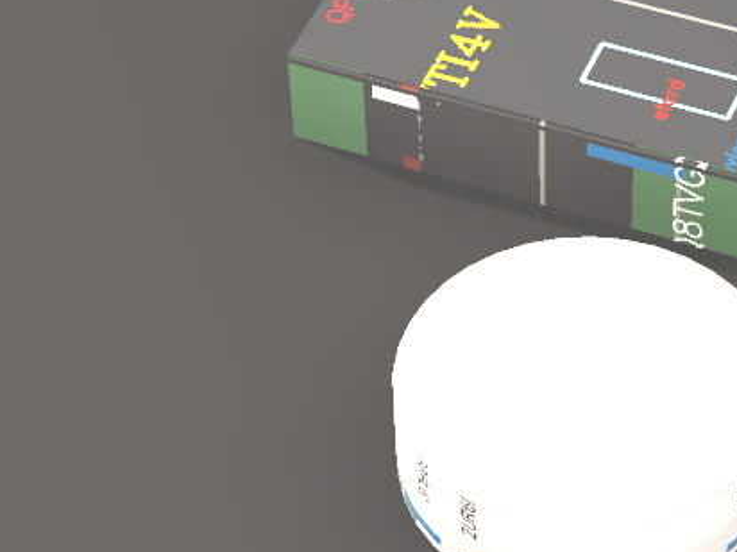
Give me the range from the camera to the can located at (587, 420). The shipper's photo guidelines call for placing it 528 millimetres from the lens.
700 millimetres
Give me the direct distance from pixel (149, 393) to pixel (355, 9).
114 millimetres
